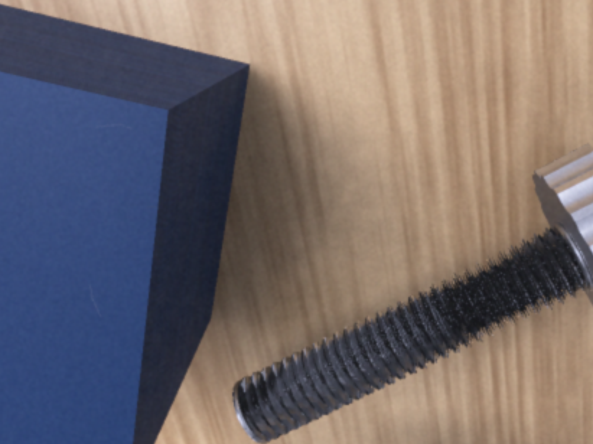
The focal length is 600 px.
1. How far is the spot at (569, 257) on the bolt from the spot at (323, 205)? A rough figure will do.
5 centimetres.
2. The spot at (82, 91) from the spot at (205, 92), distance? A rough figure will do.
2 centimetres.
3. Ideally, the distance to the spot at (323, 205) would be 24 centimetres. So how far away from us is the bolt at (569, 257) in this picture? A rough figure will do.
11 centimetres.
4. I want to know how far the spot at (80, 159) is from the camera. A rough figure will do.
8 centimetres.
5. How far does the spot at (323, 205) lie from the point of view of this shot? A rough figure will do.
14 centimetres.
